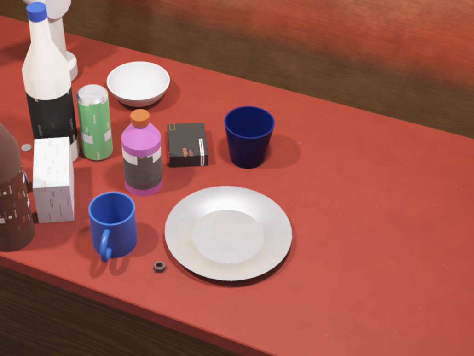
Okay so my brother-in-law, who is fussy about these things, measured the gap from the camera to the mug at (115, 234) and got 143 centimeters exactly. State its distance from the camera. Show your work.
Distance from the camera = 143.0 cm (given)
So the depth is 143.0 cm.
